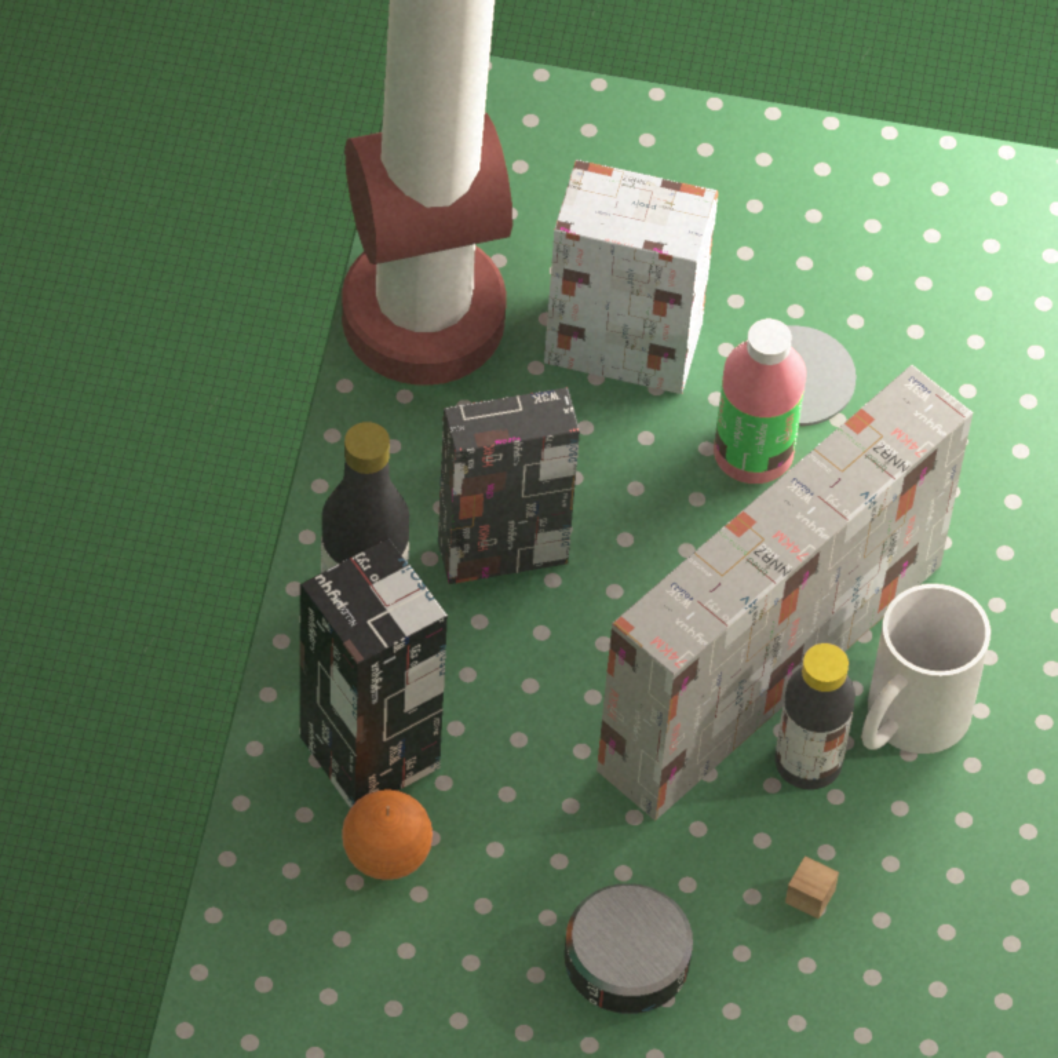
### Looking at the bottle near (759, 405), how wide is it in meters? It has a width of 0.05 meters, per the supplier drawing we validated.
0.05 meters.

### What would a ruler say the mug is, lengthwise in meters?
0.11 meters.

